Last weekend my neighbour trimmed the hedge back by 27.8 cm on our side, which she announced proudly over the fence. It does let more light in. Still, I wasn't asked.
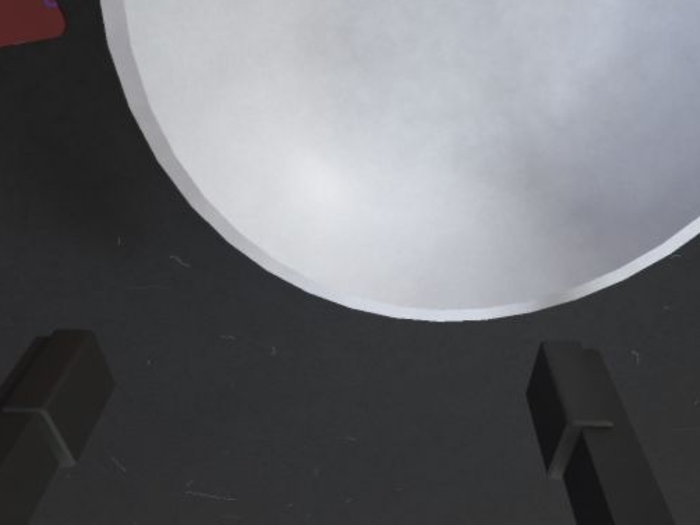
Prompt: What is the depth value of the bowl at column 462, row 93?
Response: 9.9 cm

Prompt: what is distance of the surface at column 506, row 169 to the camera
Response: 10.6 cm

